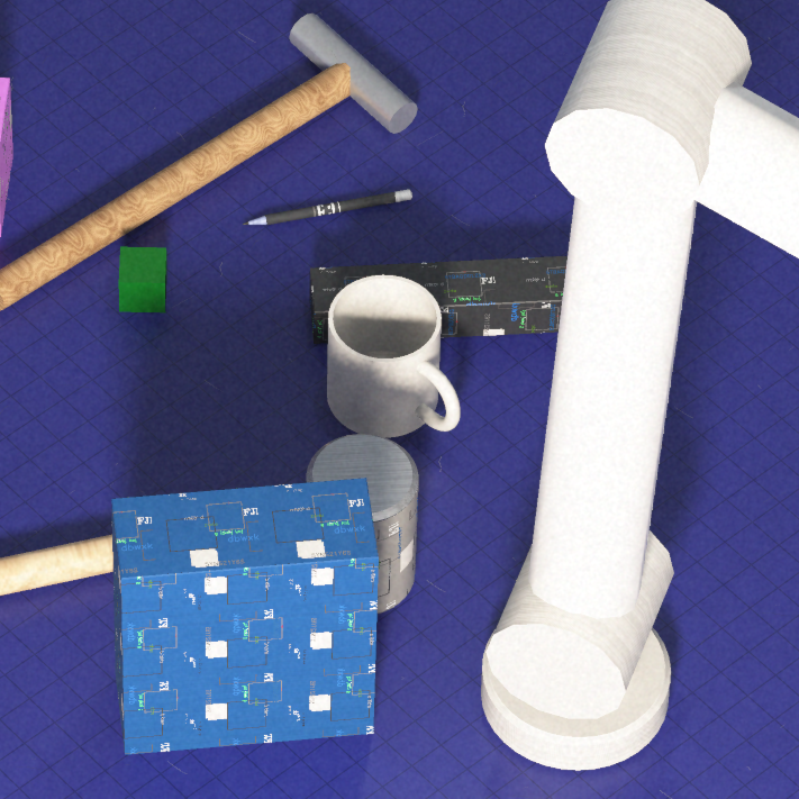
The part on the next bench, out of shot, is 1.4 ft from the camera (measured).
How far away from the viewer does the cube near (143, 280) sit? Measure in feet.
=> The depth is 14.7 ft.
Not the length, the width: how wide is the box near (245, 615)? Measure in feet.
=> My estimate is 0.6 ft.
